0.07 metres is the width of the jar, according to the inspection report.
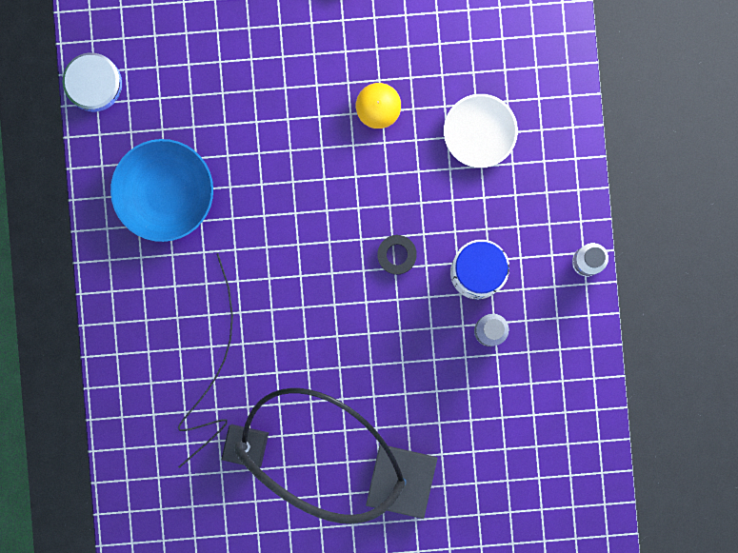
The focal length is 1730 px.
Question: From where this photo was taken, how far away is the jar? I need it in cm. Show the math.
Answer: Actual span ≈ 7.0 cm (given)
Edges: (458, 290), (500, 248)
Span in the image = √((500 - 458)² + (290 - 248)²) = 59 px
Depth = focal length × actual span / span in the image = 1730 × 7.0 / 59 = 205.3 cm
